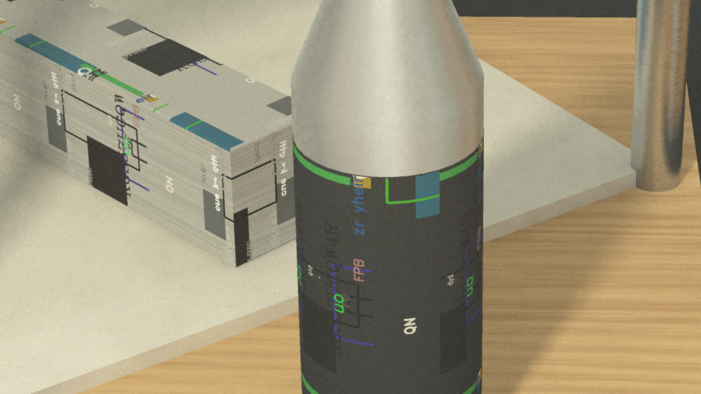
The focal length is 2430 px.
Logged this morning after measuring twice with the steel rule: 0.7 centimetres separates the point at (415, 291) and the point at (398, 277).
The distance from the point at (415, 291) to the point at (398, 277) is 0.7 centimetres.
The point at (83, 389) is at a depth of 75.9 centimetres.
